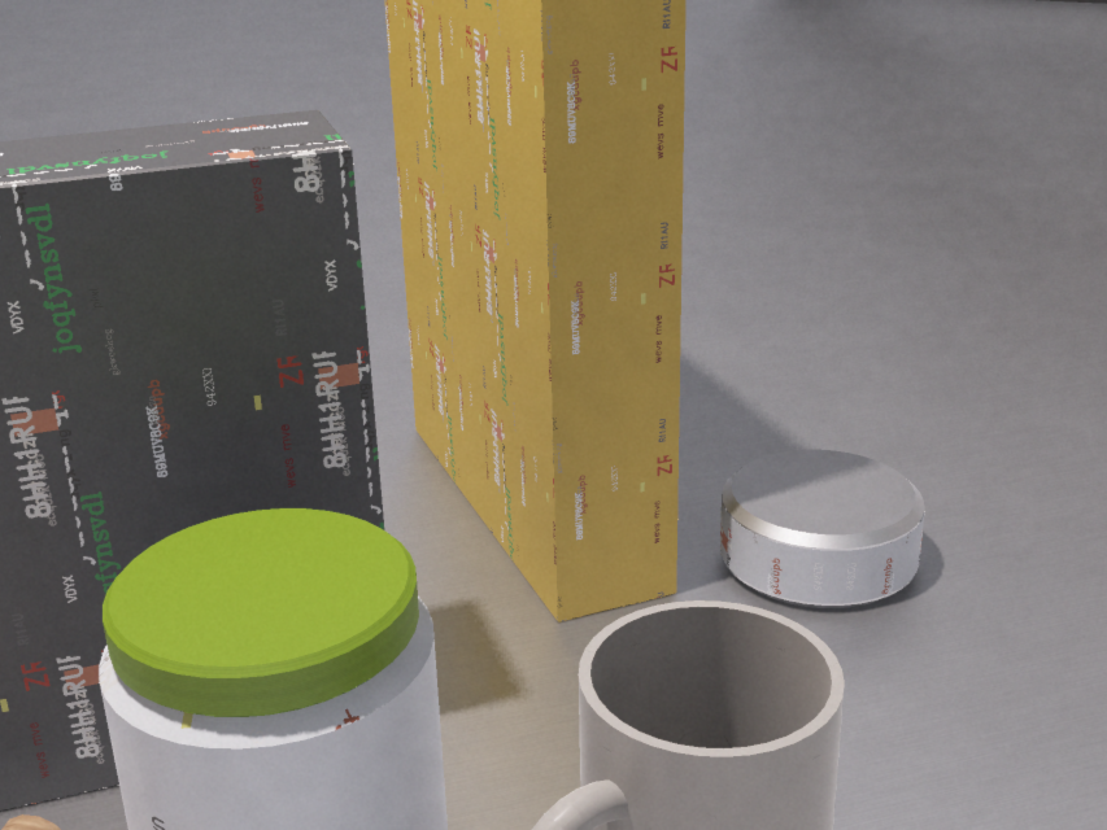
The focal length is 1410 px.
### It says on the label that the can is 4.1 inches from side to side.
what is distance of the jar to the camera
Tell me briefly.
16.8 inches from the camera.

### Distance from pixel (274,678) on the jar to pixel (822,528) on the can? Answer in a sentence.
I get 14.8 inches.

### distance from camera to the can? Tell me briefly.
28.5 inches.

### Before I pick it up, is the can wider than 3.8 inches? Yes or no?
Yes

